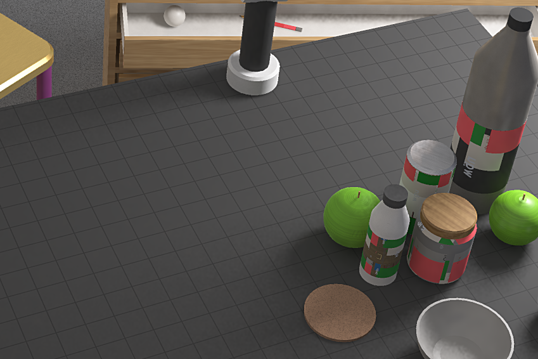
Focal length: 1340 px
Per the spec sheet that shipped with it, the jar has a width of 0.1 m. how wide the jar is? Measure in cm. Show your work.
True span: about 10.0 cm (your figure)
No estimate is needed, so the answer is 10.0 cm.
